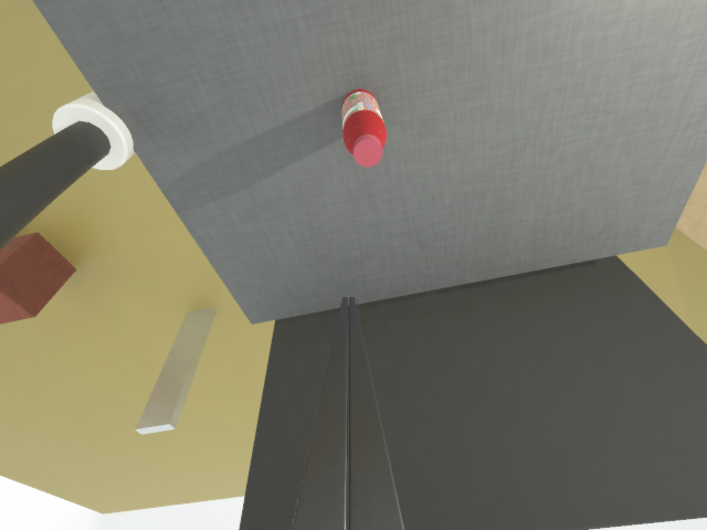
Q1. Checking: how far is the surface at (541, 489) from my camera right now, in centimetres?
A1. 51.9 cm

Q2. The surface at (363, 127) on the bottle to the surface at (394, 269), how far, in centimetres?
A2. 34.9 cm

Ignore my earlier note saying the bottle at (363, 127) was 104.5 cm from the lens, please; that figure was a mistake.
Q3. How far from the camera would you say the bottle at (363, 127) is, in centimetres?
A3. 35.7 cm

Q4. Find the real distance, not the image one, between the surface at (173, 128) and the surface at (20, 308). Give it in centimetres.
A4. 166.3 cm

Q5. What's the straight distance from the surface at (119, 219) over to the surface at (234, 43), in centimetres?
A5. 155.7 cm

